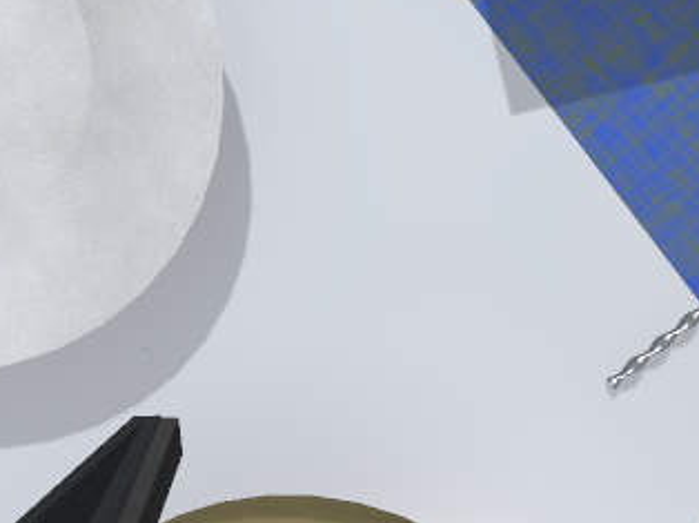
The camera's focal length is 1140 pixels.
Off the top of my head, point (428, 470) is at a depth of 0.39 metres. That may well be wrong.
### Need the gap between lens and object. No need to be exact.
about 0.31 metres

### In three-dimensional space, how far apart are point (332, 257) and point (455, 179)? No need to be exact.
about 0.04 metres

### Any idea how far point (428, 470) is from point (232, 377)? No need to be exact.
about 0.06 metres

